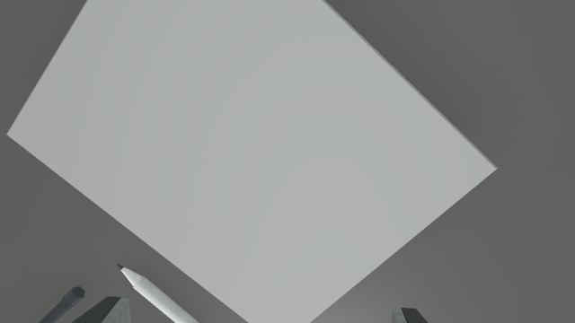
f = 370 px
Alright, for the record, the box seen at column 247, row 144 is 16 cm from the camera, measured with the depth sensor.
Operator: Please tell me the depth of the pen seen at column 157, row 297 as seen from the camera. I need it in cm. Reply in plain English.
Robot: The depth is 23 cm.
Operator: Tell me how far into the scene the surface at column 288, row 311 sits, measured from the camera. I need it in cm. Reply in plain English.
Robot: That's 19 cm.
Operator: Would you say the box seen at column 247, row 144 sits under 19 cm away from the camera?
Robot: yes
